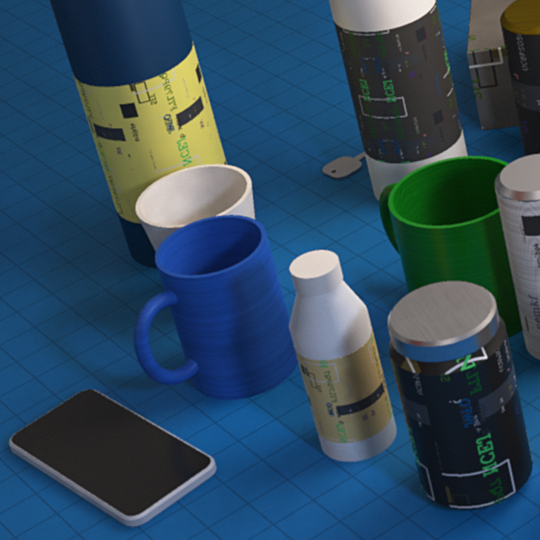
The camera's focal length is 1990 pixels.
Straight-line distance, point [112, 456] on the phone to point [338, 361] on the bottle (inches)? Around 7.1 in, point to point.
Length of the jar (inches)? I'd say 5.4 in.
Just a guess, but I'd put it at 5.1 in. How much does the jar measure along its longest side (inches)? I make the jar about 5.4 in.
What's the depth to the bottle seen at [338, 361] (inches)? 47.6 in, roughly.
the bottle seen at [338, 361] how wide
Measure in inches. 1.9 in
